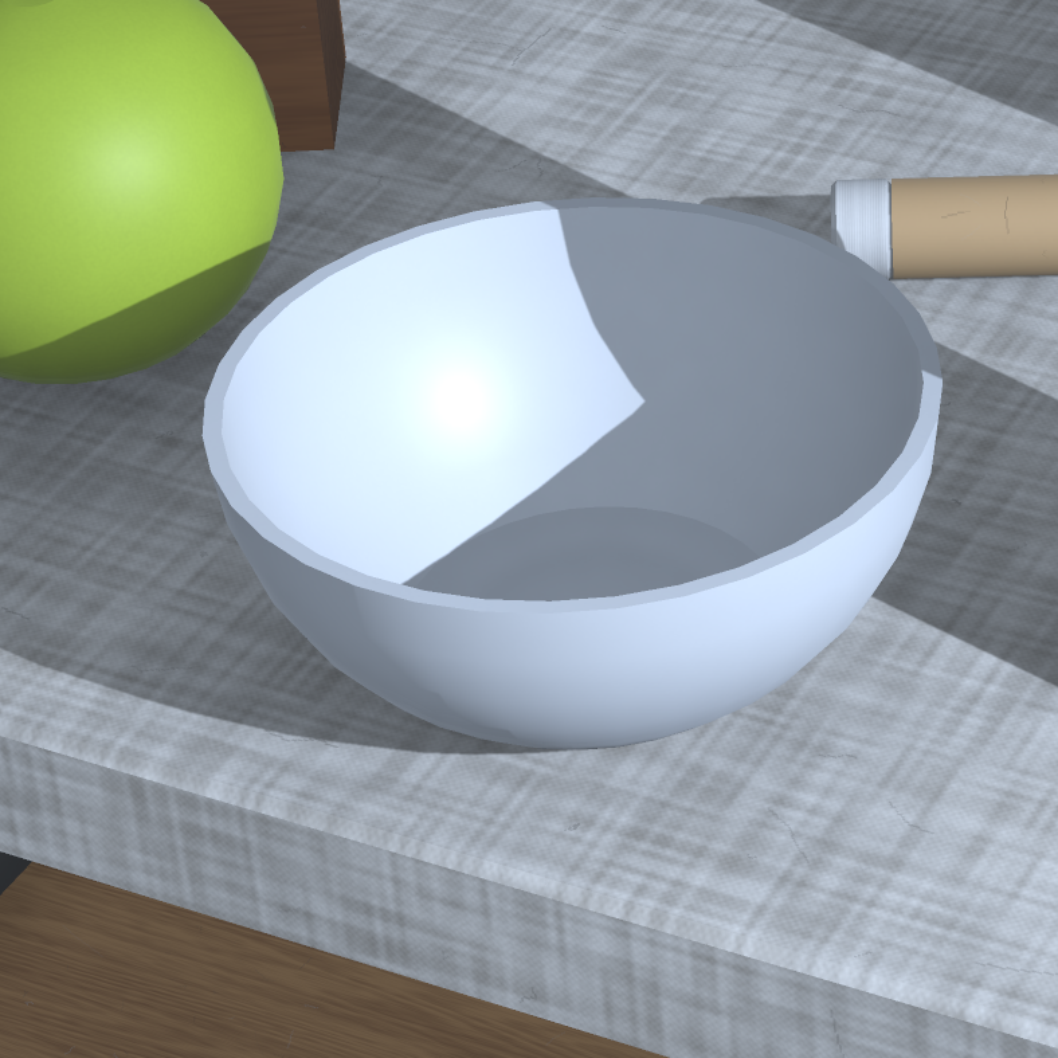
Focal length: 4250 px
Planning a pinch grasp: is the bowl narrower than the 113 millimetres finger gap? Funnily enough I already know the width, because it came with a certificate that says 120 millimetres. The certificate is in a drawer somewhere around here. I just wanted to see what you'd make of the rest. No.
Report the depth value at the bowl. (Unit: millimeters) ~785 millimetres.
